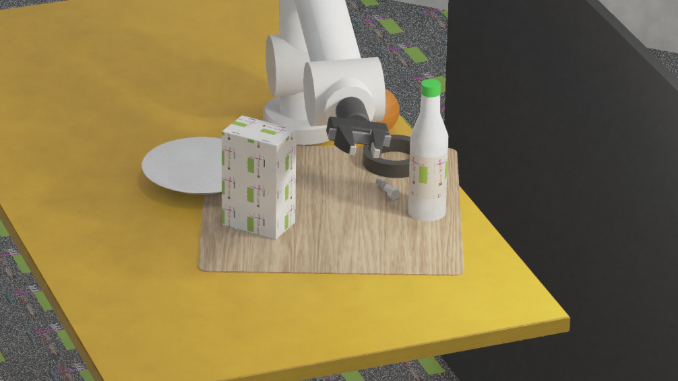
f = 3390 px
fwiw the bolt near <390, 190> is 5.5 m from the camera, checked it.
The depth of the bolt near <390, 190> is 5.5 m.
